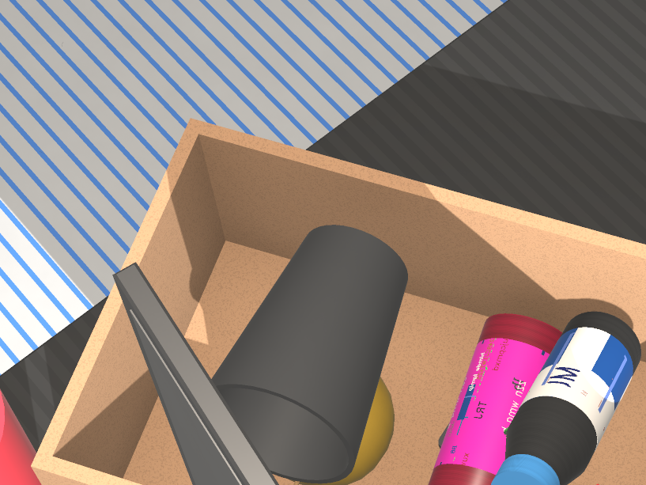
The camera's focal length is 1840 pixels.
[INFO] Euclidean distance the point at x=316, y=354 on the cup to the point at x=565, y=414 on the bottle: 4.9 inches.
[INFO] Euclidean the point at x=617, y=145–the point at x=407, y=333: 6.7 inches.
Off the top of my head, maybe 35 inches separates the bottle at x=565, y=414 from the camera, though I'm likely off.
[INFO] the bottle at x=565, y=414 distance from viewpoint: 34.3 inches.
